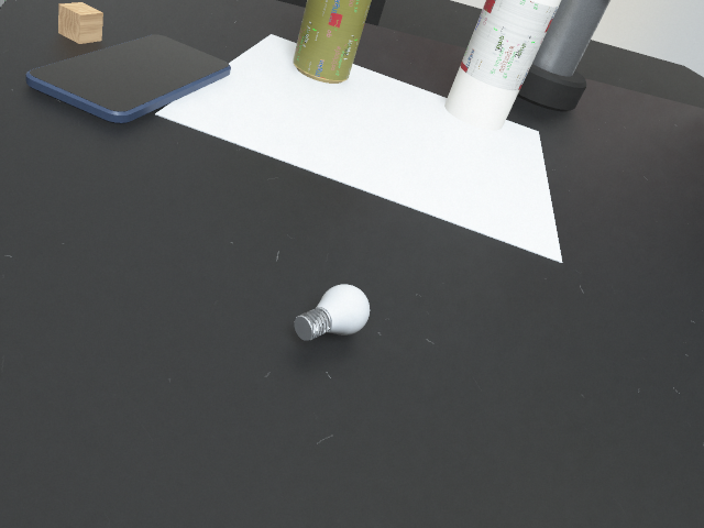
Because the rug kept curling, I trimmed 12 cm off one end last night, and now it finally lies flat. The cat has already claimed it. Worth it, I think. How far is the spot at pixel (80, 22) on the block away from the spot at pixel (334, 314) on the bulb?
~33.3 cm.

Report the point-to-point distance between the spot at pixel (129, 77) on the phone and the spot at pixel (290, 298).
~22.5 cm.

